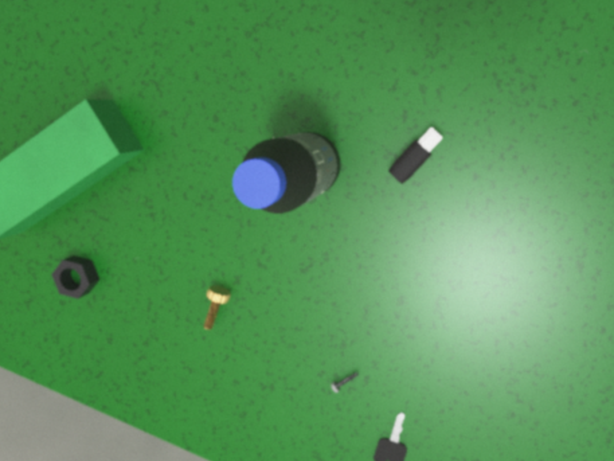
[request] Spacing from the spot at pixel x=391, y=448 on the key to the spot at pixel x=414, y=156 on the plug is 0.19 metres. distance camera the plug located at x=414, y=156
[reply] 0.365 metres
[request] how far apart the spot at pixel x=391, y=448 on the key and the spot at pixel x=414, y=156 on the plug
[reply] 0.19 metres
